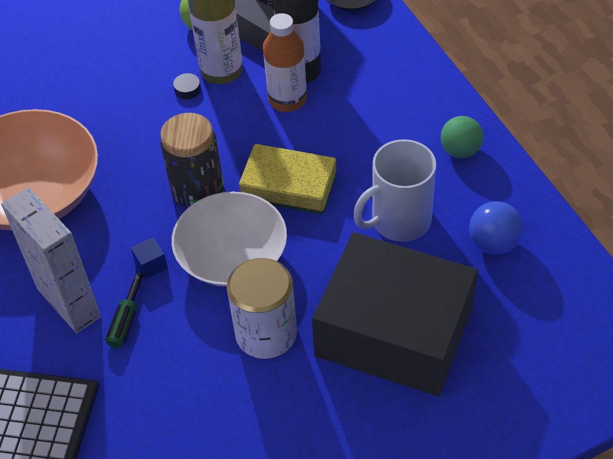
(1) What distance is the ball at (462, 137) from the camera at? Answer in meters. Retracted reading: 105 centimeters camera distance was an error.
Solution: about 1.46 m
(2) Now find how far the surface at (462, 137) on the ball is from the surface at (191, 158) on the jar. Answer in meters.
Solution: about 0.35 m
